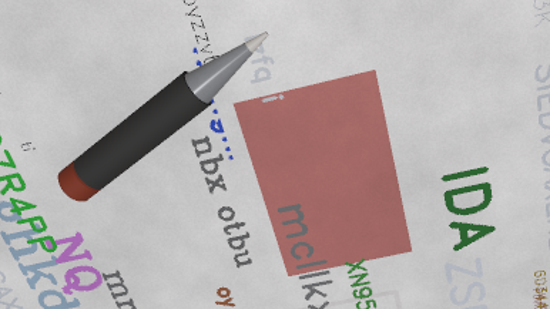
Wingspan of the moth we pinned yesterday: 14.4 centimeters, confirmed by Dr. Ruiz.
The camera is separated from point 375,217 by 23.3 centimeters.
